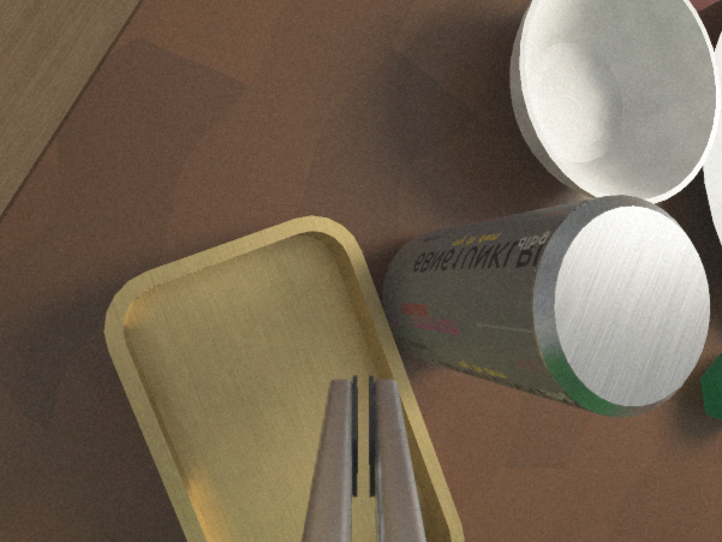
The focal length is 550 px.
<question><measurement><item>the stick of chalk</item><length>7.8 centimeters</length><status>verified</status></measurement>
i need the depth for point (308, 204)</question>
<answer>25.2 centimeters</answer>
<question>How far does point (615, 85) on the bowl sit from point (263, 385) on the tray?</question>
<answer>25.3 centimeters</answer>
